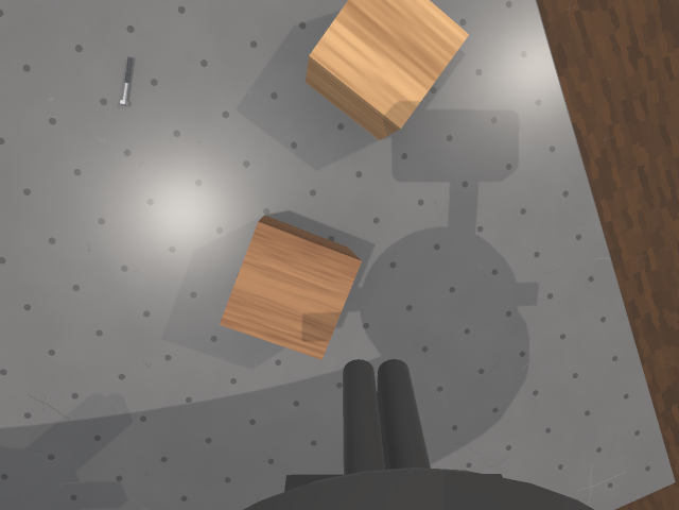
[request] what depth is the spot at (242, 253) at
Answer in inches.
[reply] 11.5 in
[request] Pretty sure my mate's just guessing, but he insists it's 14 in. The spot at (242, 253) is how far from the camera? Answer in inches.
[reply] 11.5 in
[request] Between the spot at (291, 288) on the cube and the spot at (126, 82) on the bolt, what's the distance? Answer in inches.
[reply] 6.1 in
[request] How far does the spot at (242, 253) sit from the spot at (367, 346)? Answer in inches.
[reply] 4.1 in
